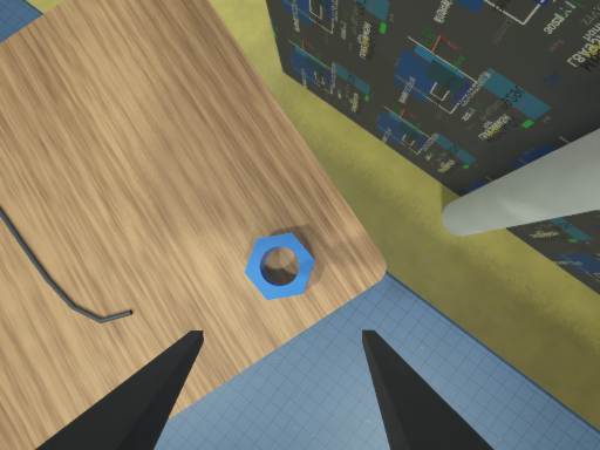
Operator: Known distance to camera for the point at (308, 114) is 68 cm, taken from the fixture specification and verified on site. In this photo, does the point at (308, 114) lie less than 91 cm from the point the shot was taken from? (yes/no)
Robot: Yes.
